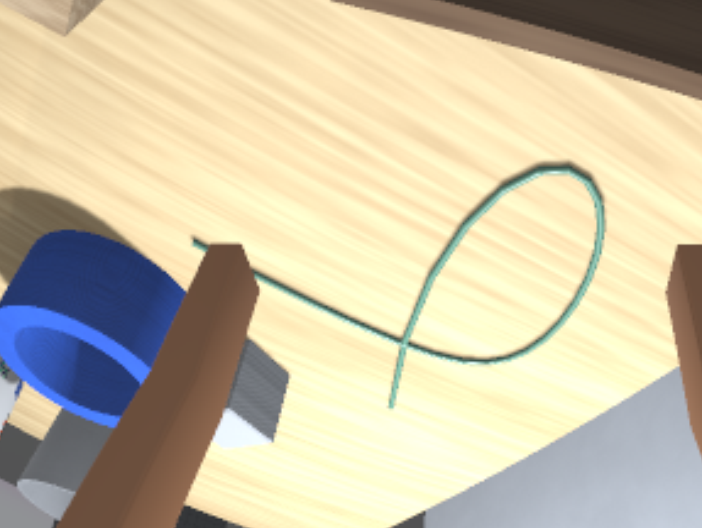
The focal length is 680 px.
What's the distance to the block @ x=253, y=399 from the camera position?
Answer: 345mm
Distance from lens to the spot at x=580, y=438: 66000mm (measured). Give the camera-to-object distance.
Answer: Roughly 522mm. The 66000mm figure must have the wrong number or unit.
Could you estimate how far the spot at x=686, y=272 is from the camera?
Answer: 96mm
